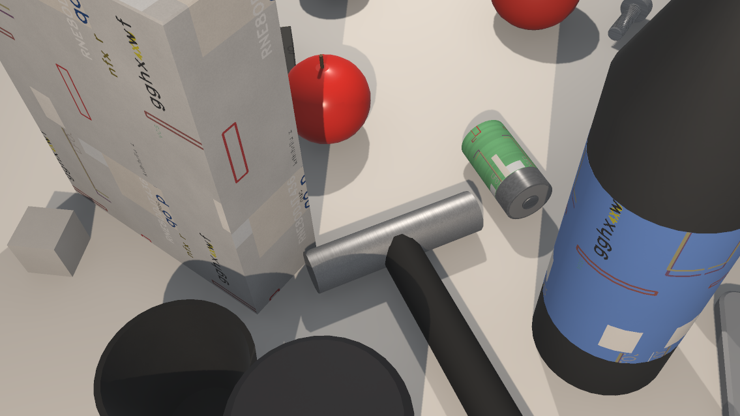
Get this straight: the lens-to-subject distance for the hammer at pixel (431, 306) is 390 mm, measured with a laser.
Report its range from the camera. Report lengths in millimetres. 390
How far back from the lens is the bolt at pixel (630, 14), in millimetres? 558
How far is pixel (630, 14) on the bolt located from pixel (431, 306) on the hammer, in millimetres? 320
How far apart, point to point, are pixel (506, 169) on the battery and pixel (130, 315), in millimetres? 249
